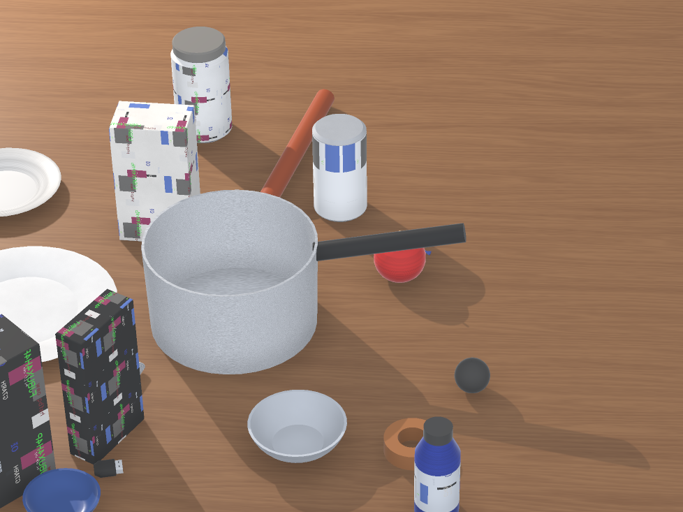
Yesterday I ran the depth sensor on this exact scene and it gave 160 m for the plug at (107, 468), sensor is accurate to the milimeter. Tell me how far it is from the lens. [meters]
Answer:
About 2.22 m, going by the photo. Is 160 m a typo?
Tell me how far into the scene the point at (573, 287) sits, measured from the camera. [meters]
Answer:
2.47 m
